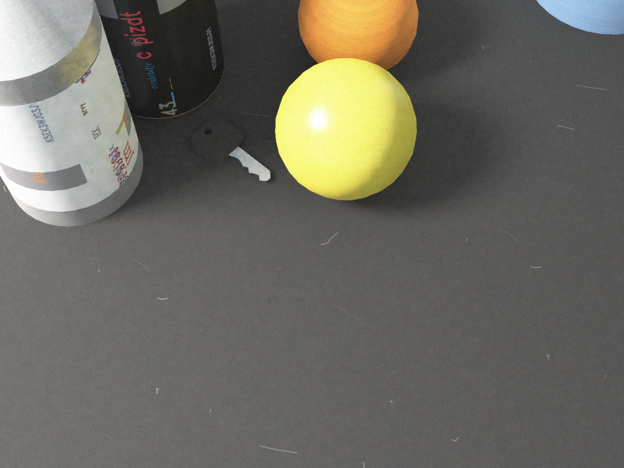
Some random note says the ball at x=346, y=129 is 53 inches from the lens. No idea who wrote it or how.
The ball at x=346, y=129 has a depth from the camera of 17 inches.
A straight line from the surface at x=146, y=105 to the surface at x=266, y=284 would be 4 inches long.
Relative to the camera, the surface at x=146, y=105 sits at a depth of 19 inches.
